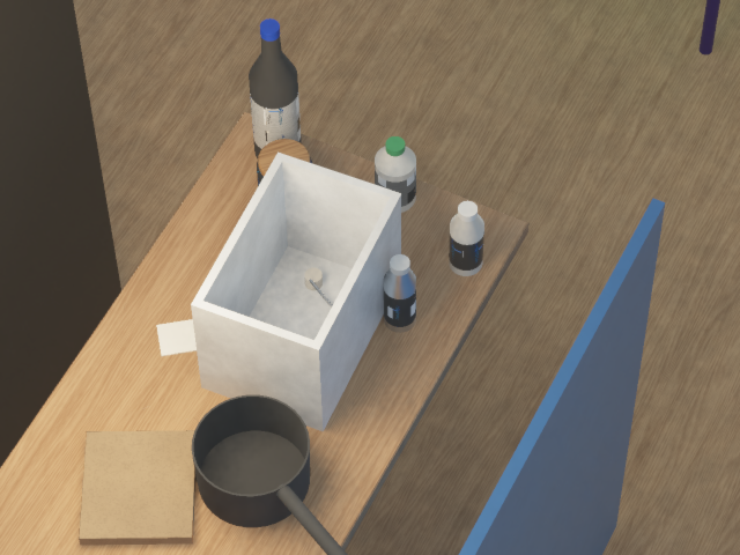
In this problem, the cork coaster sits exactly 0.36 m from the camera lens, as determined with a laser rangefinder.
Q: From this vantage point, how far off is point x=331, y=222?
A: Somewhere near 3.63 m.
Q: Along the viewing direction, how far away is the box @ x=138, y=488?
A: About 3.46 m from the camera.
